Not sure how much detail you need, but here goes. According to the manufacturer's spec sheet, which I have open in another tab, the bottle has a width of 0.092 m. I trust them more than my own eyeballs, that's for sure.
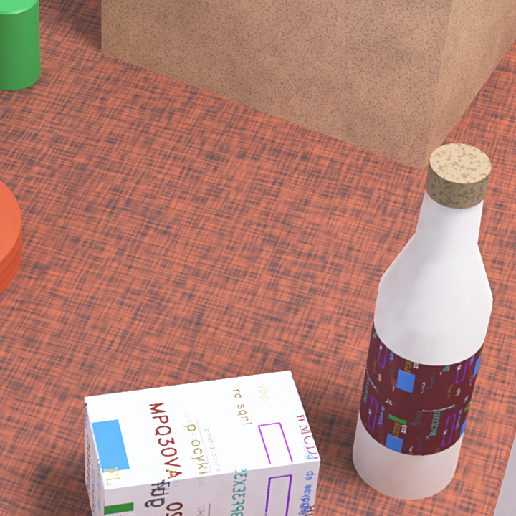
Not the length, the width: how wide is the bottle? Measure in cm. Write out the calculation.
True size: about 9.2 cm (as stated)
So the width is 9.2 cm.
